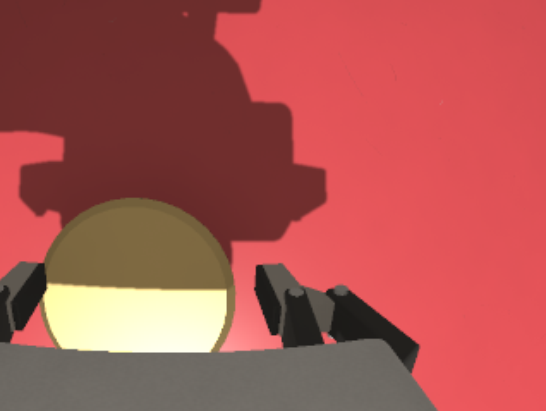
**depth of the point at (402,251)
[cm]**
The distance from the camera to the point at (402,251) is 22.2 centimeters.

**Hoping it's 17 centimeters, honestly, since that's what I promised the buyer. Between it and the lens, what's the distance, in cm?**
The depth of the point at (402,251) is 22.2 centimeters.

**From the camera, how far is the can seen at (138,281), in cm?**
The camera is separated from the can seen at (138,281) by 16 centimeters.

